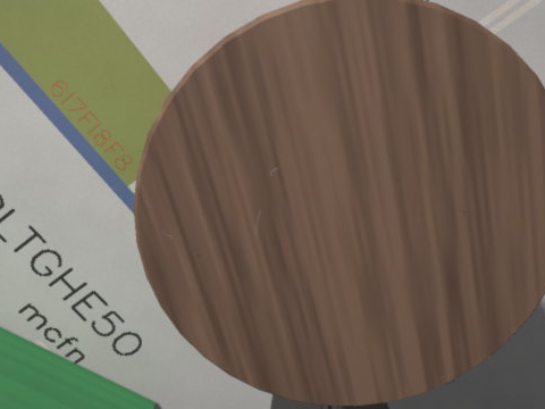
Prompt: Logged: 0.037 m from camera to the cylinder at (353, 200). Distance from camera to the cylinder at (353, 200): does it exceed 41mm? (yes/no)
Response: No.

